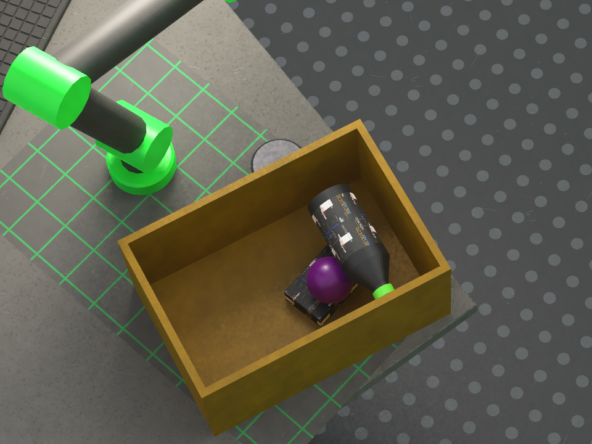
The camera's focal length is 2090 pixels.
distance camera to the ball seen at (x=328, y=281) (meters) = 2.91
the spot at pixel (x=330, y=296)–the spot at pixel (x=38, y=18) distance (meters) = 0.67
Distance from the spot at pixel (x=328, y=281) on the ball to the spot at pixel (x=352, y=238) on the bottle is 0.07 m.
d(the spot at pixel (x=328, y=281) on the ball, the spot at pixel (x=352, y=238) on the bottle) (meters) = 0.07
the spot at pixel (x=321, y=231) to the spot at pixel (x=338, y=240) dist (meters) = 0.04
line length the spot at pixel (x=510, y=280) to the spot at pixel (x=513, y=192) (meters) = 0.17
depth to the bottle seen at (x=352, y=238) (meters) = 2.74
